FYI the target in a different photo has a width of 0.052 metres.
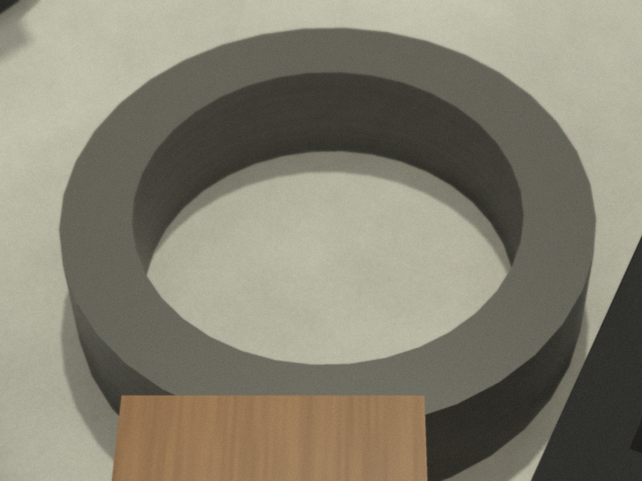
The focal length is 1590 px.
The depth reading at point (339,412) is 0.239 metres.
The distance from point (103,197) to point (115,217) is 0.006 metres.
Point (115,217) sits 0.308 metres from the camera.
